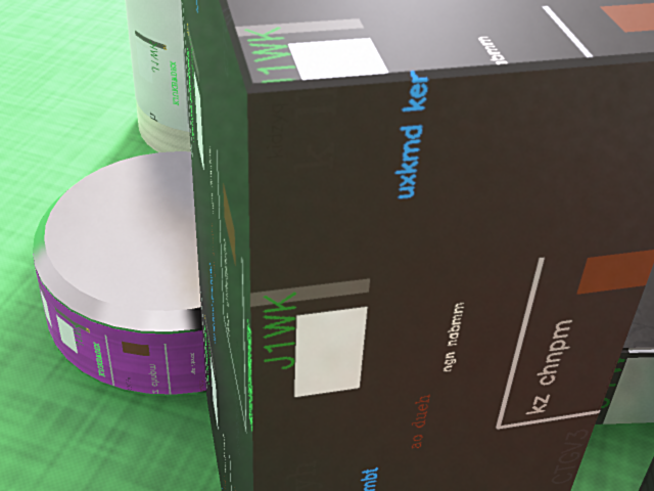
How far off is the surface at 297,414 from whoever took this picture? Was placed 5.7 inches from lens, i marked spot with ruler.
5.7 inches.

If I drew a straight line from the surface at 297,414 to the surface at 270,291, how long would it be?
1.1 inches.

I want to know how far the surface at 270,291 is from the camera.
5 inches.

